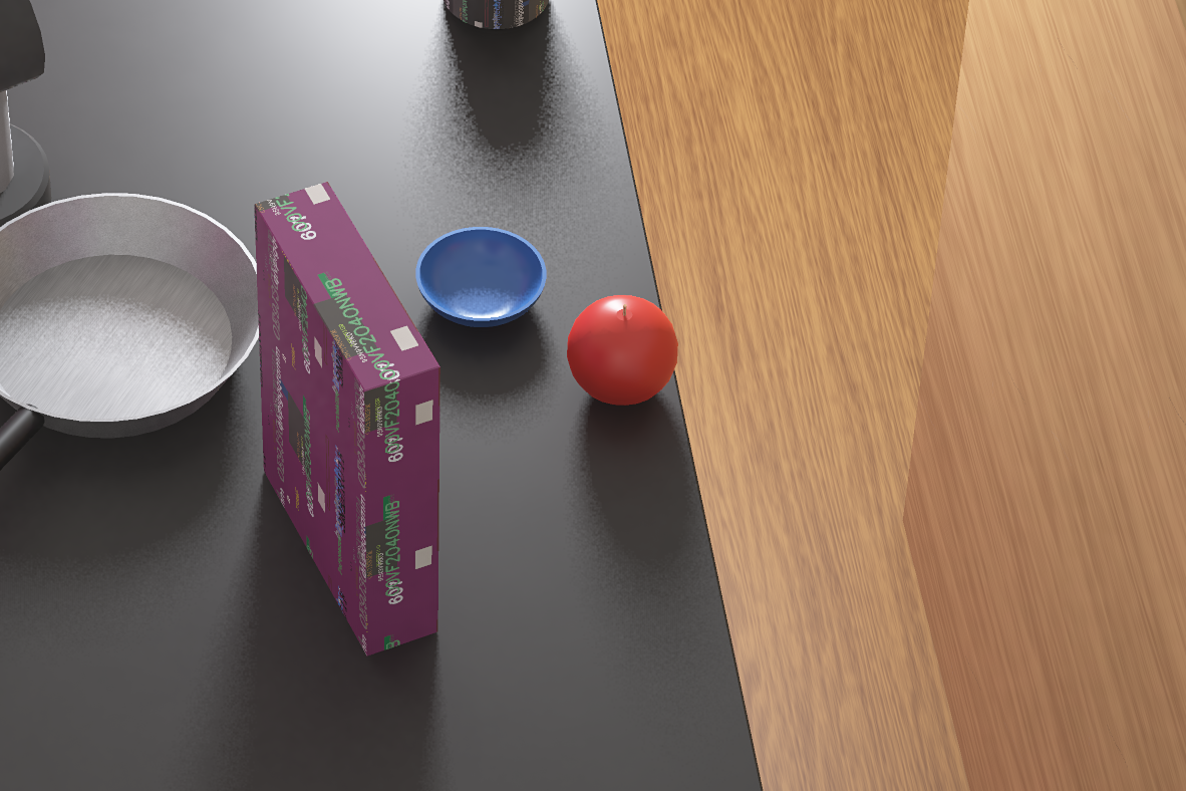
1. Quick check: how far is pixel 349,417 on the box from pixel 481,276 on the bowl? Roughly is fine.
0.4 metres.
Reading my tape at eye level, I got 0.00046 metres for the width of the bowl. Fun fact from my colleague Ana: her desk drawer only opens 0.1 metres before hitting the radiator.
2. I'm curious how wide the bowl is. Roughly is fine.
About 0.1 metres, going by the photo. Is 0.00046 metres a typo?
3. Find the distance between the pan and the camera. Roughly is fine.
3.4 metres.
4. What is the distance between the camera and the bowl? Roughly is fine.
3.4 metres.
